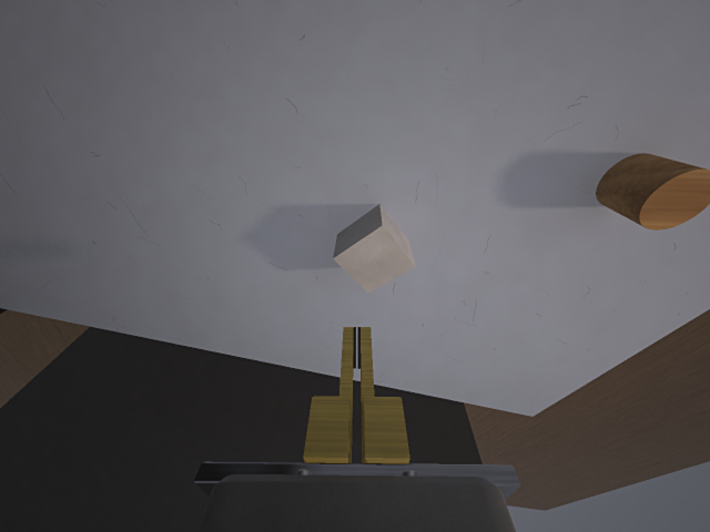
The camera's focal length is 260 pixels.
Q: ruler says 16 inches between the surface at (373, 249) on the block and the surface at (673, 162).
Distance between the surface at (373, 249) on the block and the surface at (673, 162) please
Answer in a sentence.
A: As the crow flies, the surface at (373, 249) on the block to the surface at (673, 162) is 16 inches.
